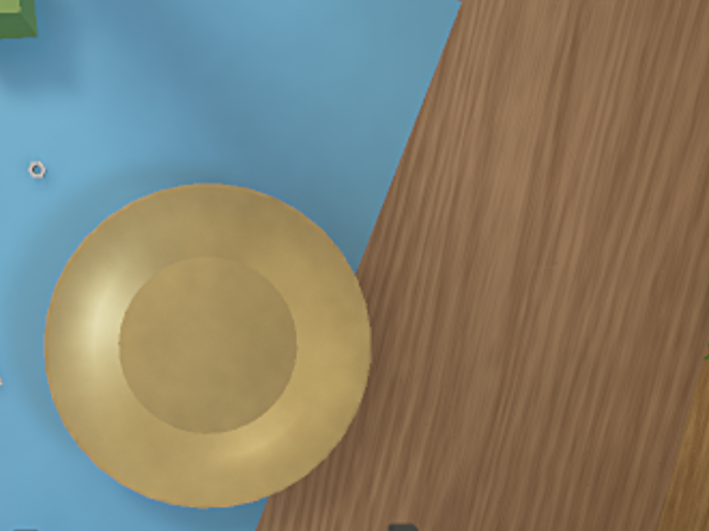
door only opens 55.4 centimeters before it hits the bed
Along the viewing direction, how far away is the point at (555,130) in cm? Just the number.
49.1
